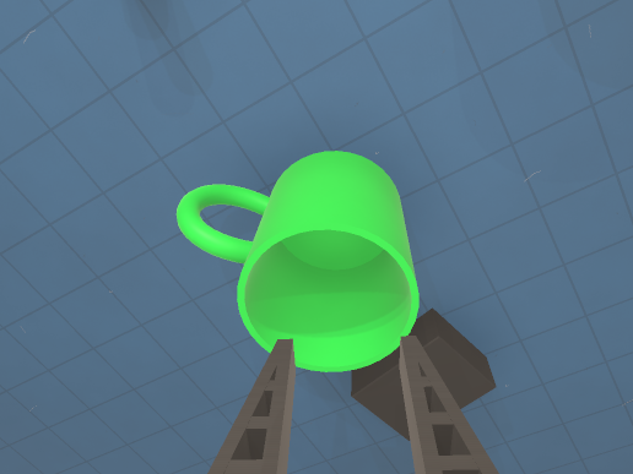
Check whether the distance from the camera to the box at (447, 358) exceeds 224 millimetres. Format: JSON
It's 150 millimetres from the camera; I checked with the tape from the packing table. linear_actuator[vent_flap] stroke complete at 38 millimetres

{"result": false}

